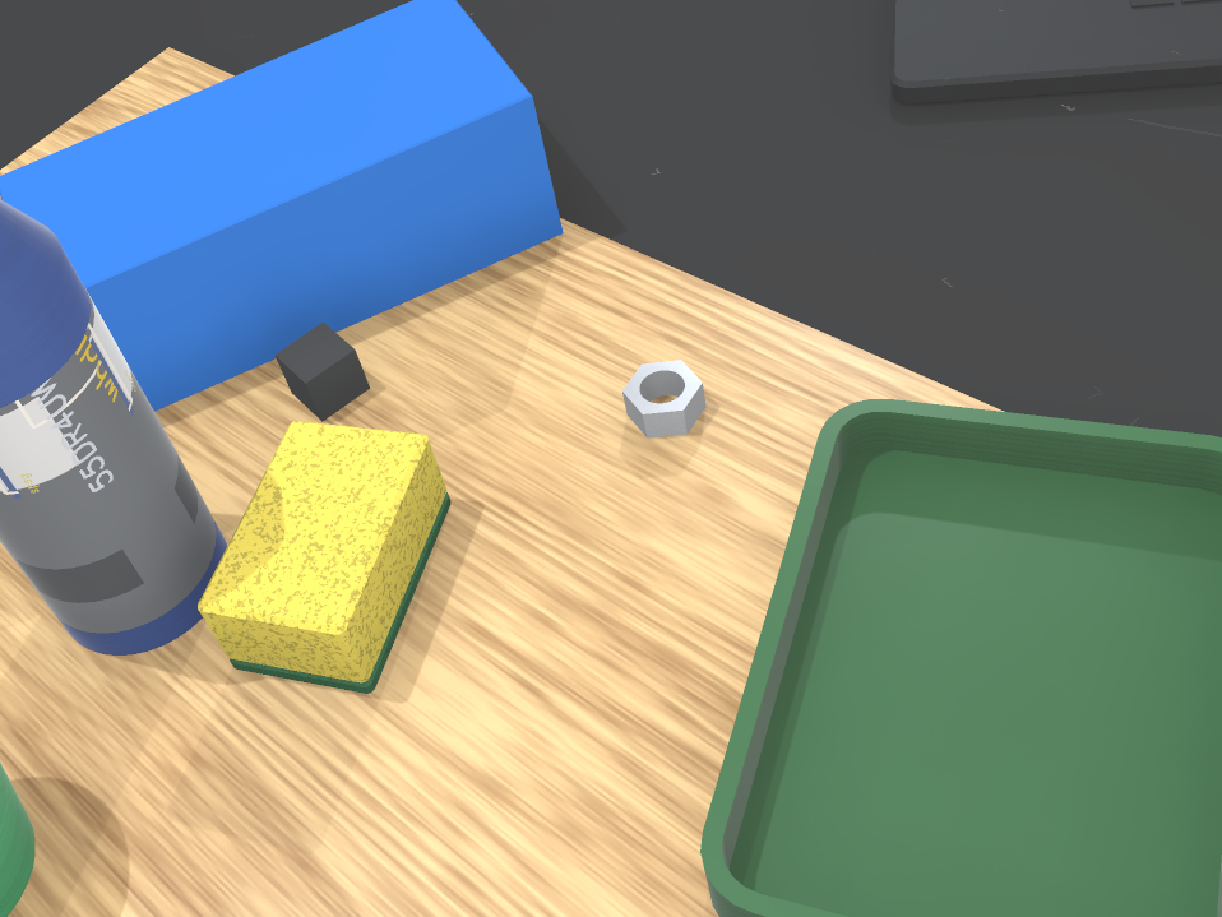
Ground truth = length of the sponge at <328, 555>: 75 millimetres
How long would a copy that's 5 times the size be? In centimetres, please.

37.5 cm

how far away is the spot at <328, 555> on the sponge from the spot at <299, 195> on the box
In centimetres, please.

12.7 cm

